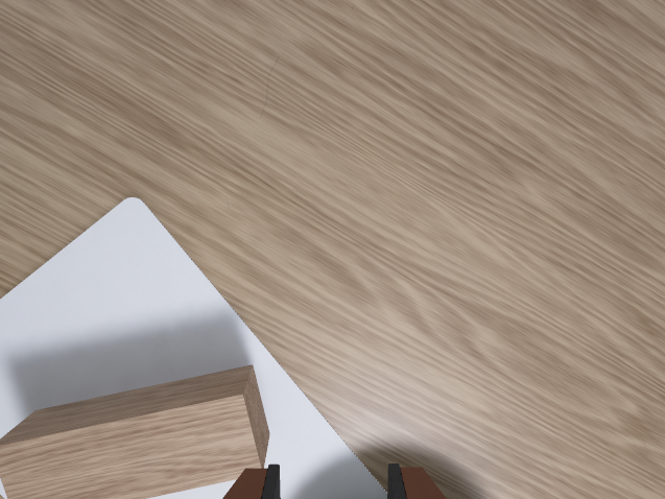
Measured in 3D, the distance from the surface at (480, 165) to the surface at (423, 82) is 68 millimeters.
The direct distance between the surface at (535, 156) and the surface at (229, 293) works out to 233 millimeters.
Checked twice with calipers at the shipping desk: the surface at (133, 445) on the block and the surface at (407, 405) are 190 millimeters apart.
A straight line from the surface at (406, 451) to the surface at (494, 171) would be 217 millimeters long.
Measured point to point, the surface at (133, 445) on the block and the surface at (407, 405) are 190 millimeters apart.
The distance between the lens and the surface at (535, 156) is 322 millimeters.
